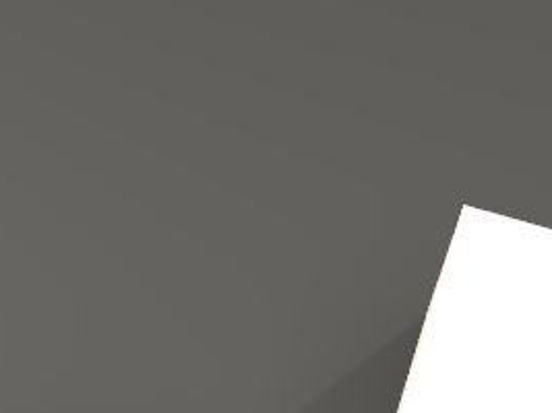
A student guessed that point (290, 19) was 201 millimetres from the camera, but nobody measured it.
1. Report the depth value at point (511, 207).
215 millimetres
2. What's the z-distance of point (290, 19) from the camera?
254 millimetres
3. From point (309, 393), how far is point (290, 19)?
125 millimetres
